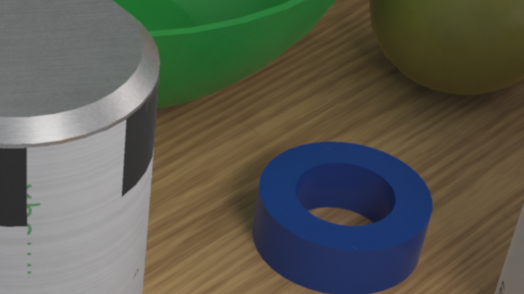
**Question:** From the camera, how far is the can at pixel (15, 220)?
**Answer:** 30.2 cm.

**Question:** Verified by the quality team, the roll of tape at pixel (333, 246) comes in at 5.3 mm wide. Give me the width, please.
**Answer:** 5.3 mm can't be right. It looks like about 5.3 cm.

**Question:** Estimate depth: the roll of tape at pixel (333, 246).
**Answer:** 41.7 cm.

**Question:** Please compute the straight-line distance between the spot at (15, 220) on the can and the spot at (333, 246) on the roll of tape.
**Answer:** 14.8 cm.

